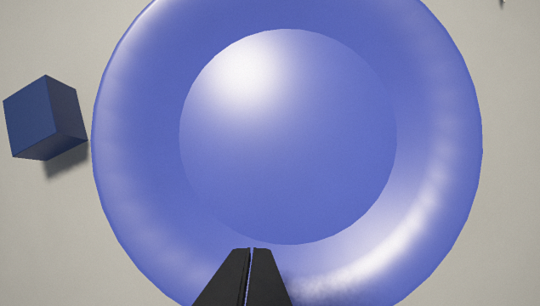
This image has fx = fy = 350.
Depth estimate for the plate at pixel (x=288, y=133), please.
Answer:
I'd say 7.1 inches.
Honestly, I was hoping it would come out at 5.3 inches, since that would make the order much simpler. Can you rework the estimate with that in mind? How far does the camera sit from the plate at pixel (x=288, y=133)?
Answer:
The camera is 7.1 inches from the plate at pixel (x=288, y=133).
